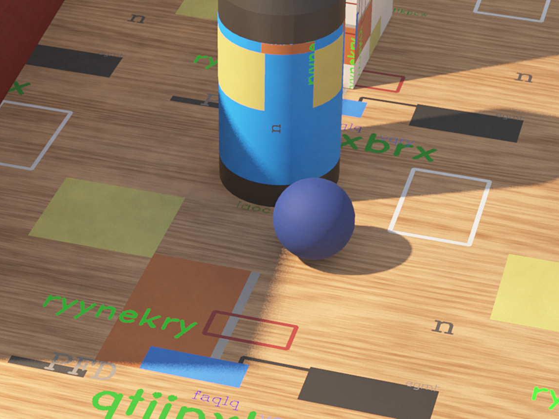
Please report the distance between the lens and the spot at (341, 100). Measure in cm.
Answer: It's 96.7 cm away.
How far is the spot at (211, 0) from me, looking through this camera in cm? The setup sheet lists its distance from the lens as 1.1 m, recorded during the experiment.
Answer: I'll go with the given 110 cm.
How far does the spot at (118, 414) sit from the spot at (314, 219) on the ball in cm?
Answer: It comes to 14 cm.
